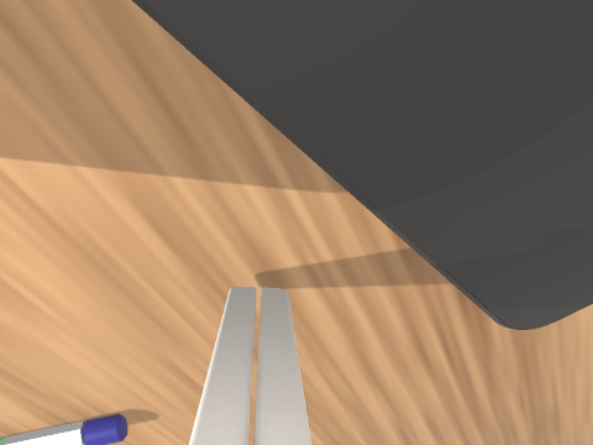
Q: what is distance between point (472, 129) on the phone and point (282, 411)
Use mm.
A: ~50 millimeters
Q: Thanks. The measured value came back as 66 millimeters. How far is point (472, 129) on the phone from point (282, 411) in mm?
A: 66 millimeters
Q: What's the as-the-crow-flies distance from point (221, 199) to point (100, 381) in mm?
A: ~85 millimeters
